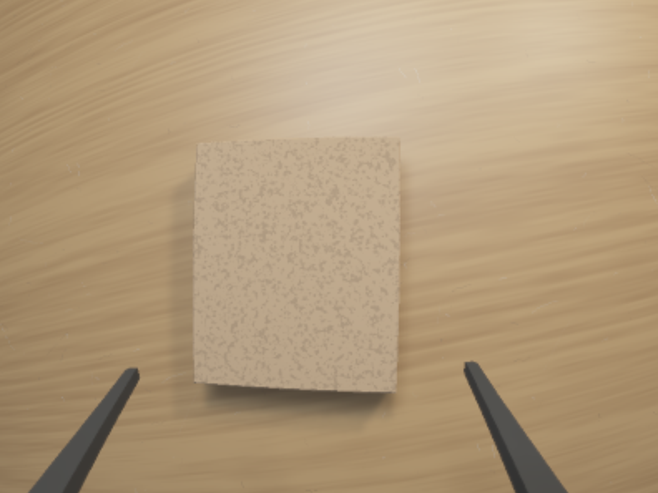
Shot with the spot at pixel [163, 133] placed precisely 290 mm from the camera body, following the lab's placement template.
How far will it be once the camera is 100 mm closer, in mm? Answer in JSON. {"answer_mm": 190}
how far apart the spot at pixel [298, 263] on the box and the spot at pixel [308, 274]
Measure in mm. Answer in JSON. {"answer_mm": 8}
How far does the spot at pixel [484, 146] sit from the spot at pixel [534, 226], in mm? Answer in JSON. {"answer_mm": 55}
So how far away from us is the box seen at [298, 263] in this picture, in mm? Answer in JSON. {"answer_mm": 248}
